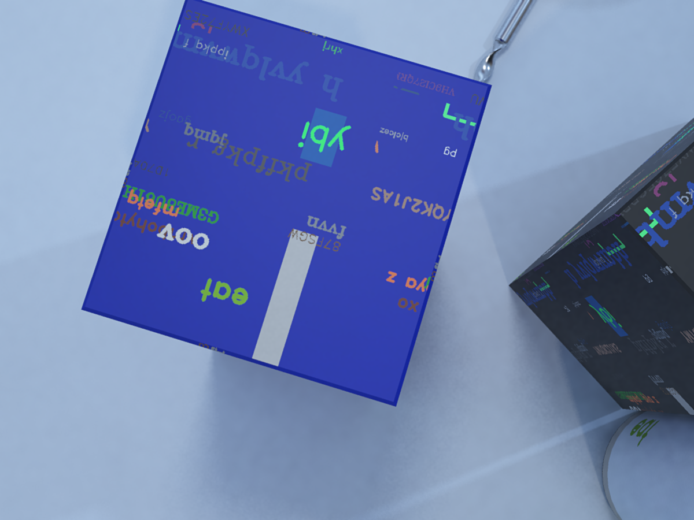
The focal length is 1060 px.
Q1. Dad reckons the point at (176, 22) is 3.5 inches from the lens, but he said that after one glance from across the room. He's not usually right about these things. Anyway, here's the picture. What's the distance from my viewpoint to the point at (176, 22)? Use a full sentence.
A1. In camera coordinates, the point at (176, 22) has a depth of 16.7 inches.

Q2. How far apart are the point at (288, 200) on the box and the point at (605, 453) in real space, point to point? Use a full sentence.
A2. The point at (288, 200) on the box and the point at (605, 453) are 9 inches apart.

